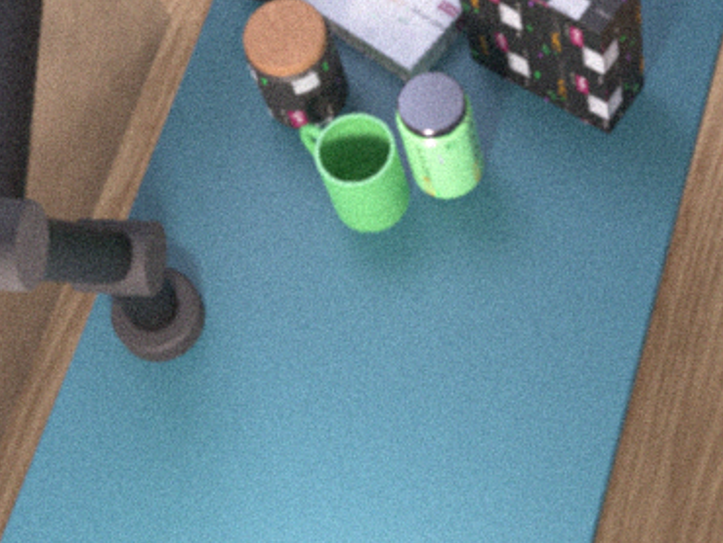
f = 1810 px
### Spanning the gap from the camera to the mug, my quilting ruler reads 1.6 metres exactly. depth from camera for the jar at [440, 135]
about 1.48 metres

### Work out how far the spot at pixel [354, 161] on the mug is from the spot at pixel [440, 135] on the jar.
about 0.14 metres

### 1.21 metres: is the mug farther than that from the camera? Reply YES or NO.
YES

